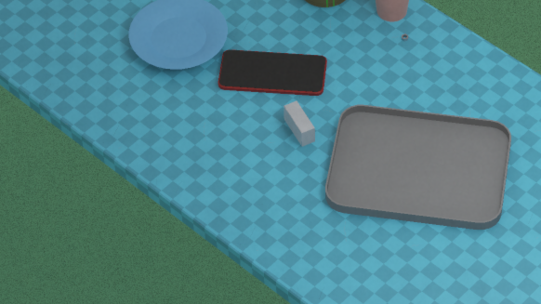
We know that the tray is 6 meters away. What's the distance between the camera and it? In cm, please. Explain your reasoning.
Depth ≈ 600.0 cm (from the question)
So the depth is 600.0 cm.
